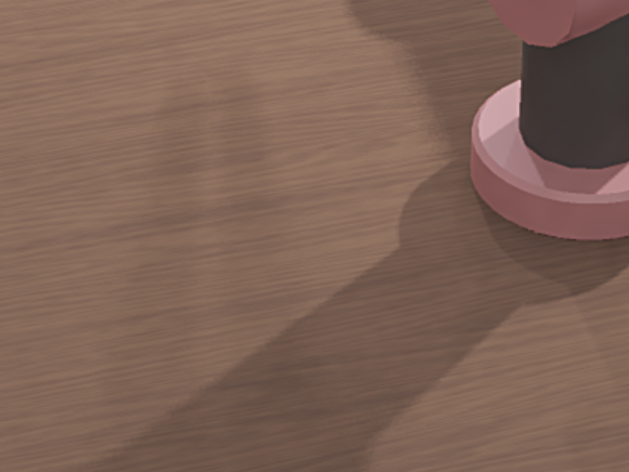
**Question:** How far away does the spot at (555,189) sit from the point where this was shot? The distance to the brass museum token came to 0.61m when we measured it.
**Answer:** 1.81m

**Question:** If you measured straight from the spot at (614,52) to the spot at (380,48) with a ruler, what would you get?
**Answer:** 0.25m

